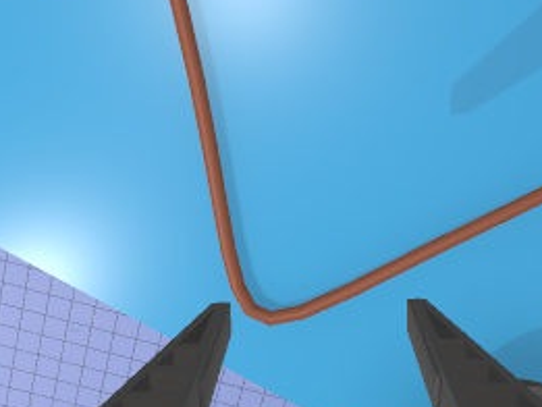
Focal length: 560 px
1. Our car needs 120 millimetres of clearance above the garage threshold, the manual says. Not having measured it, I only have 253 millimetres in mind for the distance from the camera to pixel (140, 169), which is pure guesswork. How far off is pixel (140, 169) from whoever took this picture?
Depth: 236 millimetres.
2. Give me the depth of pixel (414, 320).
The camera is 146 millimetres from pixel (414, 320).
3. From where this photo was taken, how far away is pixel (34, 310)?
263 millimetres or so.
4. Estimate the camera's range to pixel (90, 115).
Around 232 millimetres.
